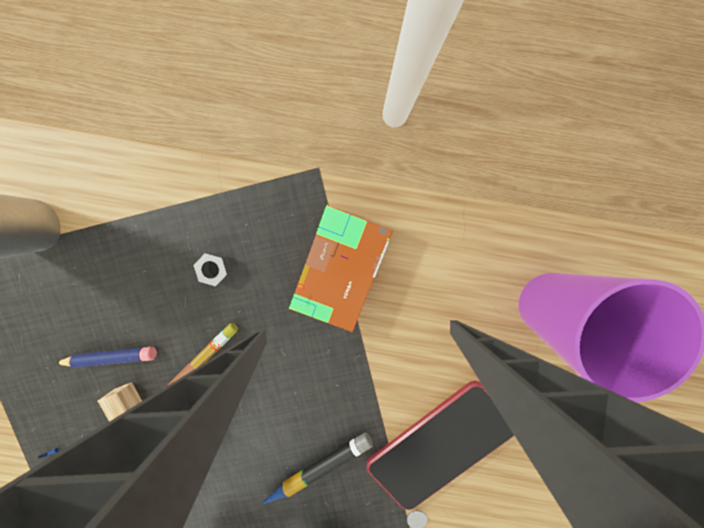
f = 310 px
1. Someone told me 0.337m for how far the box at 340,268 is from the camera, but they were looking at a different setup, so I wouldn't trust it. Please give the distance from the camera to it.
Its depth is about 0.26m.
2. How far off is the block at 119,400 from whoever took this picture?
Around 0.284m.
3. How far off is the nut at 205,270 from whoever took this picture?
About 0.28m.
